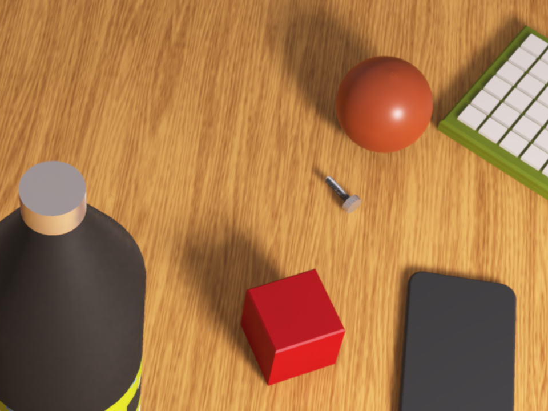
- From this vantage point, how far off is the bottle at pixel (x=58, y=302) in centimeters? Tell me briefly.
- 63.7 cm or so.
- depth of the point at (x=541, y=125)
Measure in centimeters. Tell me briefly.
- Around 104.1 cm.
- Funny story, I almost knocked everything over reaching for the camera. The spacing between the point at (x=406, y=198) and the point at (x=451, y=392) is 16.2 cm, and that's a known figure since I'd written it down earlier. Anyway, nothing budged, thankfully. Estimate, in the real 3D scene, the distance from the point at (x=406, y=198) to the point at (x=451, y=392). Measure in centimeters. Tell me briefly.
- It comes to 16.2 cm.
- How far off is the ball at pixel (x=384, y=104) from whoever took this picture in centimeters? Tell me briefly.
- 97.1 cm from the camera.
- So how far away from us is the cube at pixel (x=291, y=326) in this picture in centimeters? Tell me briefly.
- That's 88 cm.
